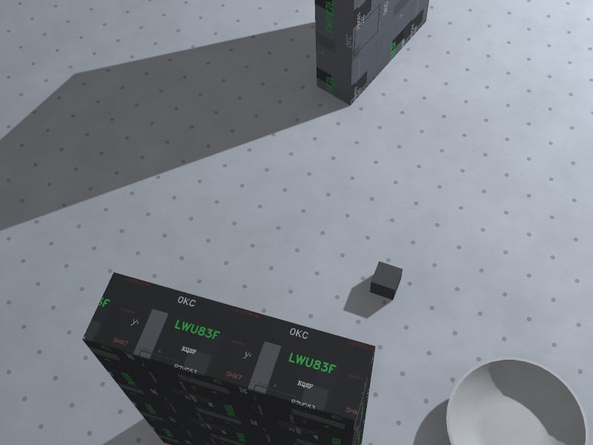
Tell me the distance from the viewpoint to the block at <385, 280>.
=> 87.6 centimetres
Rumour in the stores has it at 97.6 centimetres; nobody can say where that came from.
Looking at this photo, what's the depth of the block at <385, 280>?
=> 87.6 centimetres
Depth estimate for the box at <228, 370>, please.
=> 54 centimetres
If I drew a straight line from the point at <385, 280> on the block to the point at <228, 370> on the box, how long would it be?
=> 36.9 centimetres
